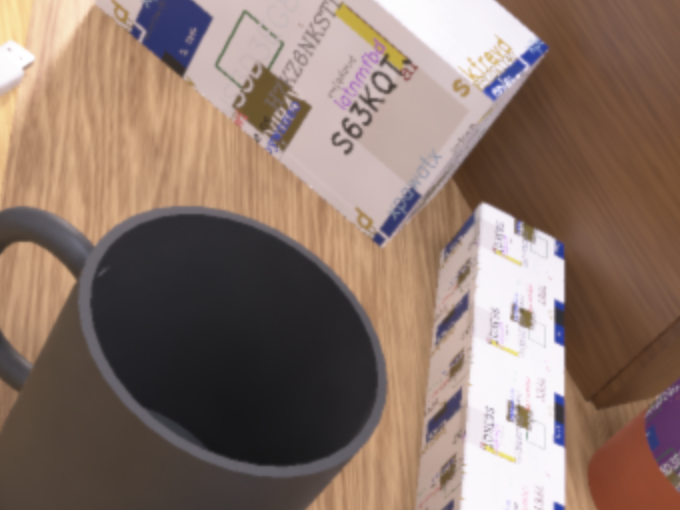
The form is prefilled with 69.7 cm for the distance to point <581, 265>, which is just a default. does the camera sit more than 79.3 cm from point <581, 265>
No.

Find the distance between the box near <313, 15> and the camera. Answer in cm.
50.4 cm.

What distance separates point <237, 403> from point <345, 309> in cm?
6.6 cm.

